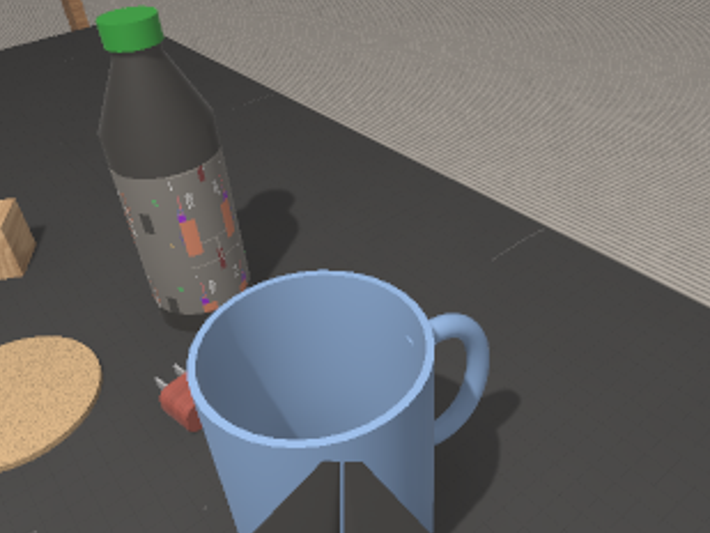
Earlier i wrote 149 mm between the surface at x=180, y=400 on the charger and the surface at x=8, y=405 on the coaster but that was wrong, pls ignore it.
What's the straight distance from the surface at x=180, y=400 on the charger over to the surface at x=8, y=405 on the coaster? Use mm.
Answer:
109 mm
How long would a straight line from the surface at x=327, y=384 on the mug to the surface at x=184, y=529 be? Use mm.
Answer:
94 mm
